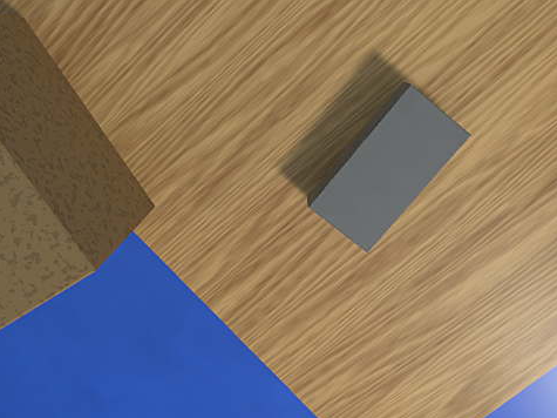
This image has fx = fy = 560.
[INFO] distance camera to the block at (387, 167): 23.7 cm
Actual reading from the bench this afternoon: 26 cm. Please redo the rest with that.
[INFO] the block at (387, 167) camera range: 26 cm
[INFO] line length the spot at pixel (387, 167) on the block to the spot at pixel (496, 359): 13.1 cm
